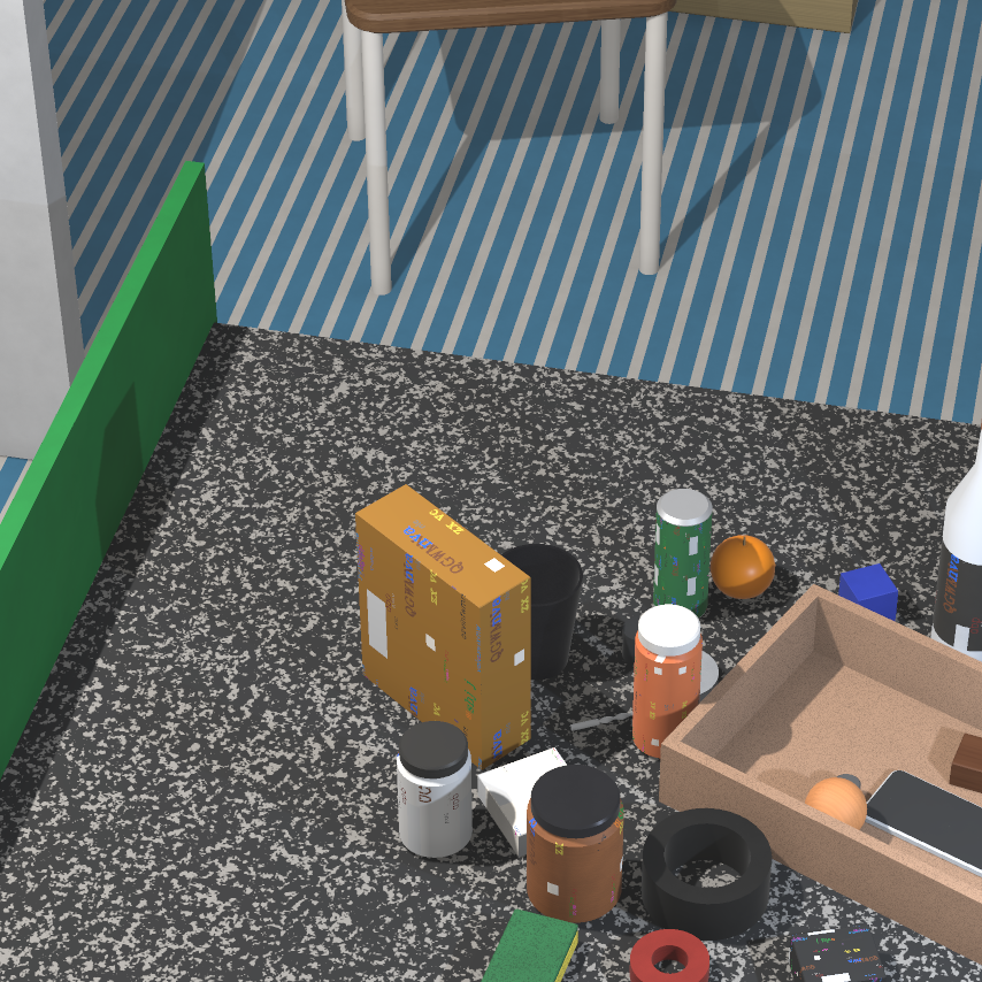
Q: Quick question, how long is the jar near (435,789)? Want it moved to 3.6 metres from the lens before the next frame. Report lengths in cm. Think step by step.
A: Distance from the camera ≈ 278.8 cm
Edges: (433, 721), (435, 857)
Size in pixels = √((435 − 433)² + (857 − 721)²) = 136 px
Focal length ≈ 3160 px
Physical size = distance from the camera × size in pixels / focal length = 278.8 × 136 / 3160 = 12.0 cm
